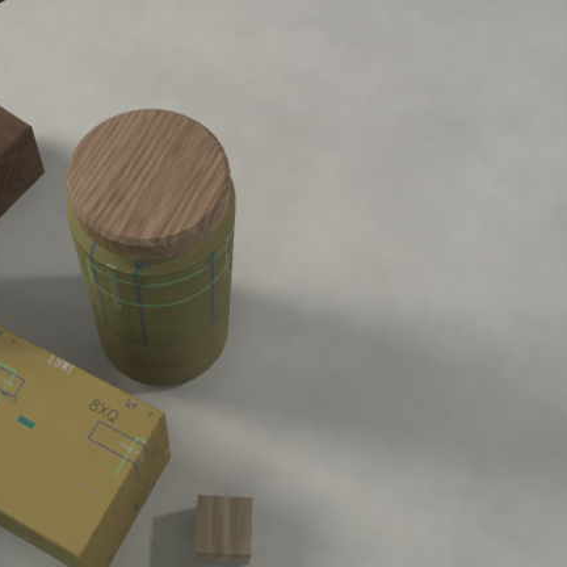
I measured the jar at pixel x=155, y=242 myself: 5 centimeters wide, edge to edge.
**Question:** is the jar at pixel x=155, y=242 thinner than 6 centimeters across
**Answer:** yep

